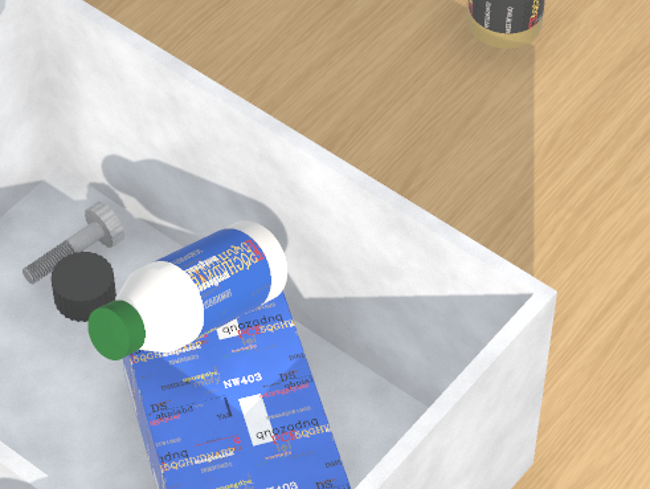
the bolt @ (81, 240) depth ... 1.4 meters
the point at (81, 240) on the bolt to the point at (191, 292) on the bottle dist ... 0.2 meters
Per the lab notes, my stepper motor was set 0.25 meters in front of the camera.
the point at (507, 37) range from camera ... 1.5 meters
